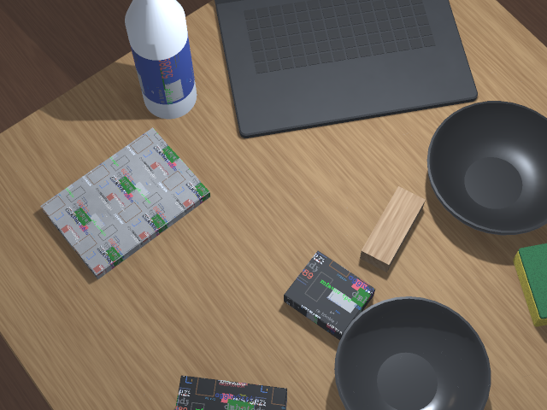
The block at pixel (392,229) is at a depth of 1.27m.
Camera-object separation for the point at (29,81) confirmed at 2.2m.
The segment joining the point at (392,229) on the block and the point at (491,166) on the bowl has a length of 0.179m.
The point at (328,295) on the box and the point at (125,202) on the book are 0.302m apart.
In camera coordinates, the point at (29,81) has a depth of 2.2m.
